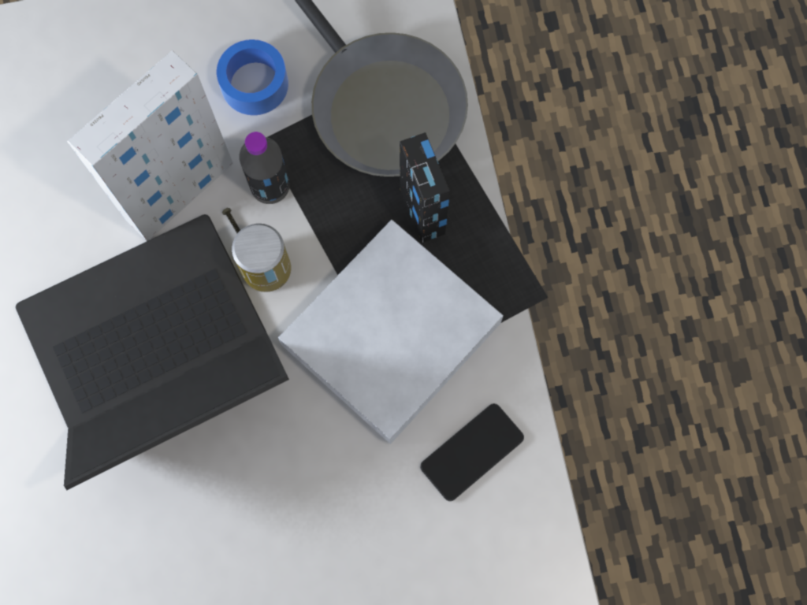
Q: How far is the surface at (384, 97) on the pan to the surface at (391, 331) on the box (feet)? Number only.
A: 1.3
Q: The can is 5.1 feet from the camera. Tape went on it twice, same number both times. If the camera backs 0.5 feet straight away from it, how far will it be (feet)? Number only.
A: 5.6
